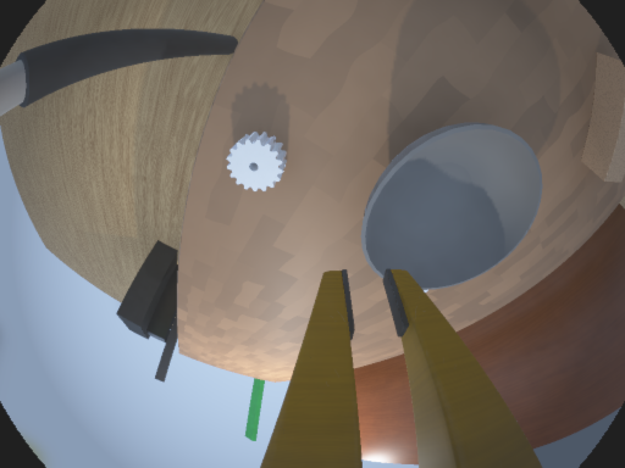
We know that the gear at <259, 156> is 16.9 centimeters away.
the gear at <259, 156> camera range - 16.9 centimeters
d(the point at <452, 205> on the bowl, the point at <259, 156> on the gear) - 20 centimeters
